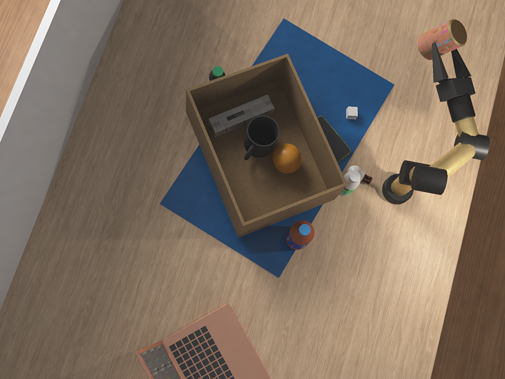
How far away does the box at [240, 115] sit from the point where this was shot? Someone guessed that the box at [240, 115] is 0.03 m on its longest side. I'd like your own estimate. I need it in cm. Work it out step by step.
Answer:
Physical size ≈ 19.3 cm
Edge pixels: (210, 128), (271, 103)
Size in pixels = sqrt((271 - 210)^2 + (128 - 103)^2) = 66 px
Focal length ≈ 710 px
Distance from the camera = focal length * physical size / size in pixels = 710 * 19.3 / 66 = 207.6 cm
